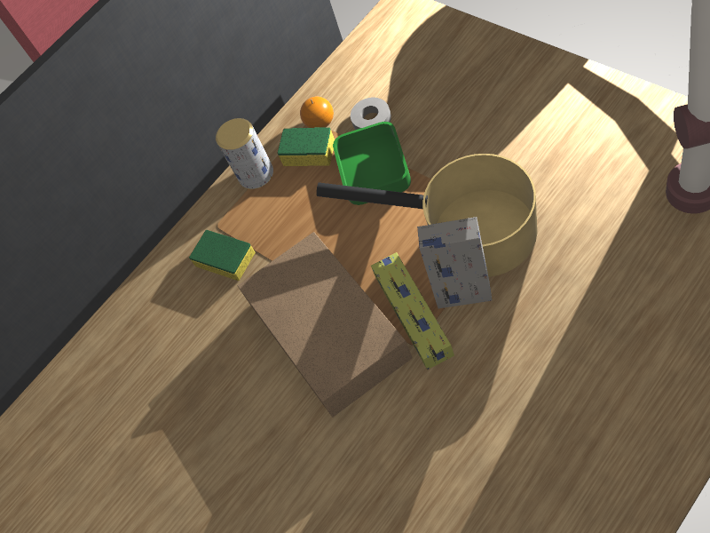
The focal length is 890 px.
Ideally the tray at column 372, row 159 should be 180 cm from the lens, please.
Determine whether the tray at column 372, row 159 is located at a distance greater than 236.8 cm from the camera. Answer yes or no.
no
